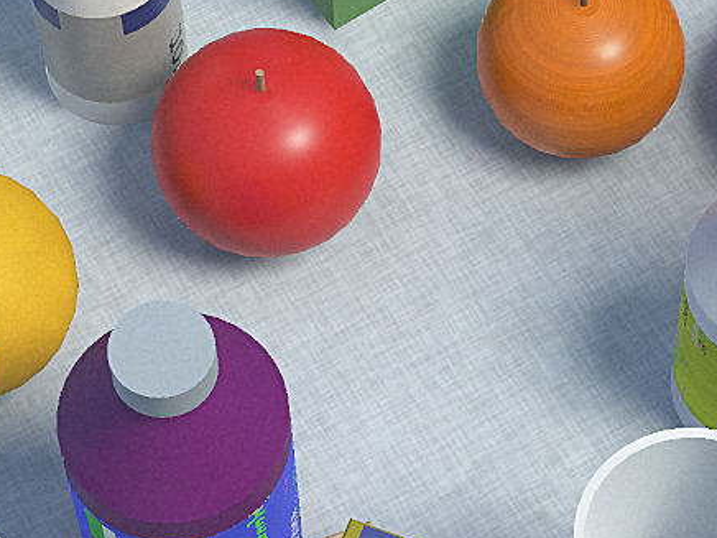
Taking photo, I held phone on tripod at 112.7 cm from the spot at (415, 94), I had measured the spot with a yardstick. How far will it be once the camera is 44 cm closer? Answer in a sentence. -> Going by the figure you gave, it's 68.7 cm.
